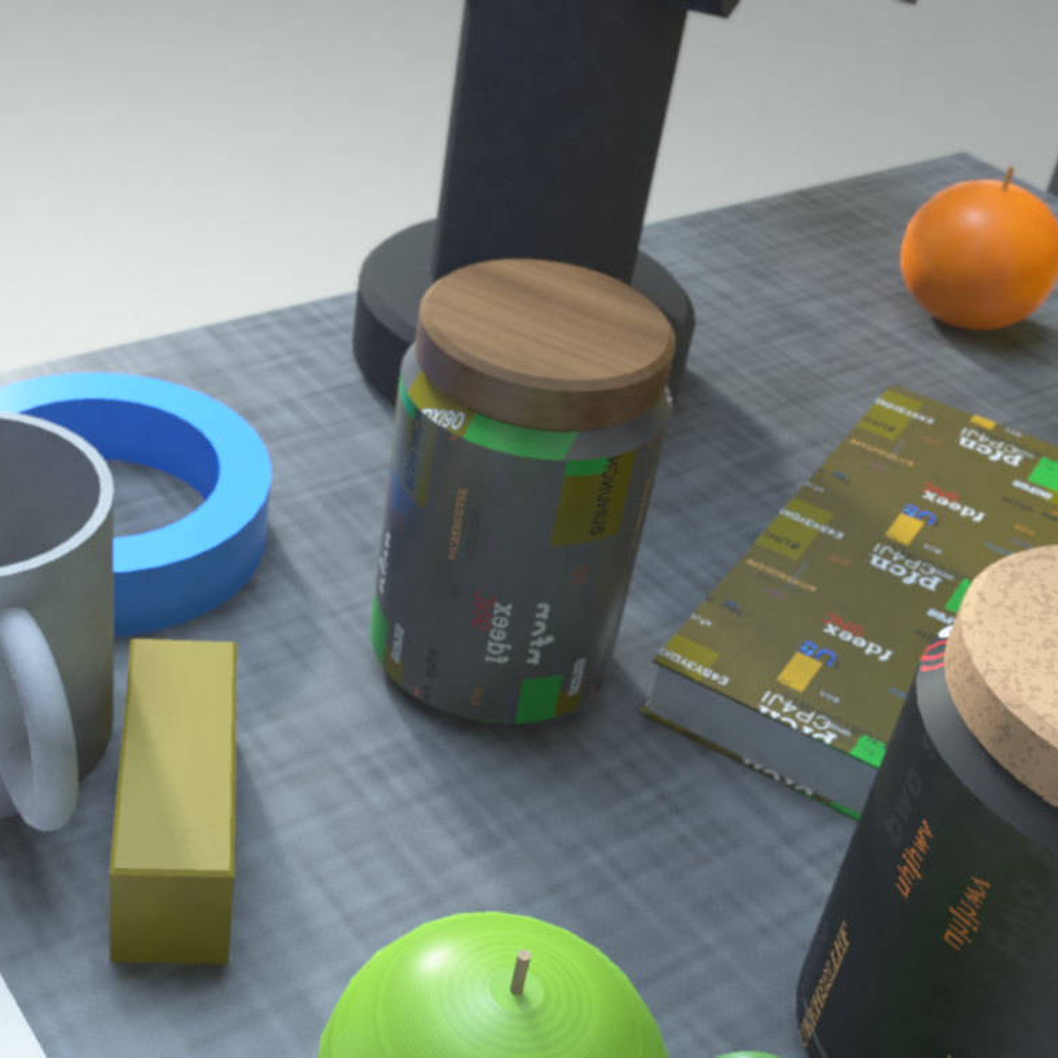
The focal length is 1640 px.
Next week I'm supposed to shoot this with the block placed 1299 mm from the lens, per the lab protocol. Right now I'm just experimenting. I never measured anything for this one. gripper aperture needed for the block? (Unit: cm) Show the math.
Depth ≈ 38.1 cm
Edges: (116, 800), (234, 802)
Span in the image = √((234 - 116)² + (802 - 800)²) = 118 px
Physical span = depth · span in the image / focal length = 38.1 · 118 / 1640 = 2.7 cm
